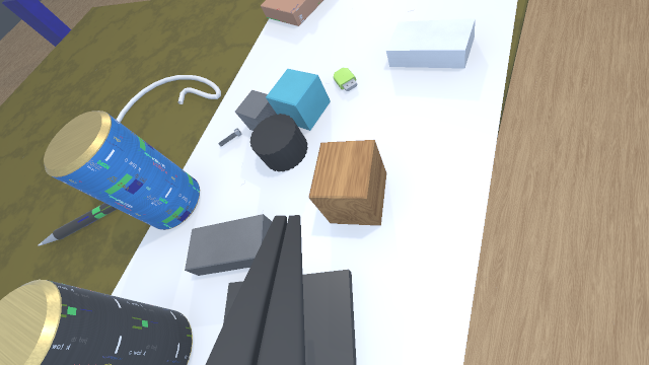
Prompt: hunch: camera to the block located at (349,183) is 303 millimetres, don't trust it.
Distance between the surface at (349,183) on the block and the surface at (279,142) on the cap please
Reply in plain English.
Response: The direct distance between the surface at (349,183) on the block and the surface at (279,142) on the cap works out to 104 millimetres.

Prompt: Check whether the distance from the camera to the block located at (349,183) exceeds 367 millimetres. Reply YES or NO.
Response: NO

